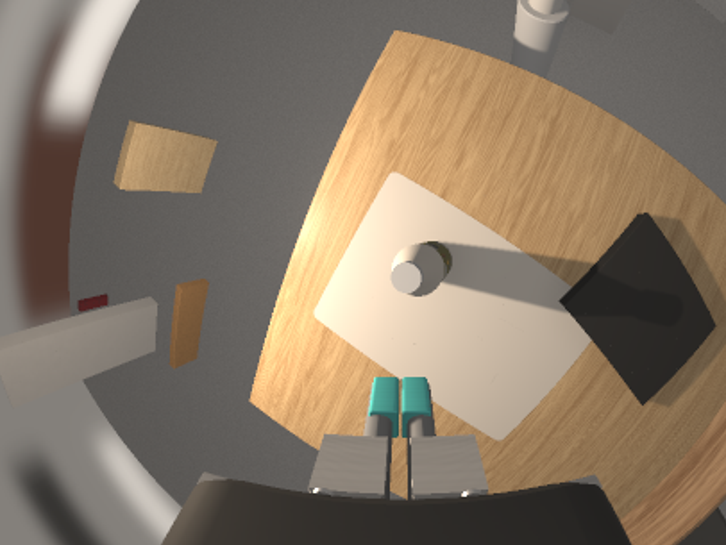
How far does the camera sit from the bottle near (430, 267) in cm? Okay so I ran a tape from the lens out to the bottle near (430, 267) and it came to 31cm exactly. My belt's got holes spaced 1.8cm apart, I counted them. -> 31cm
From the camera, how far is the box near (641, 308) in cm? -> approximately 30.4cm
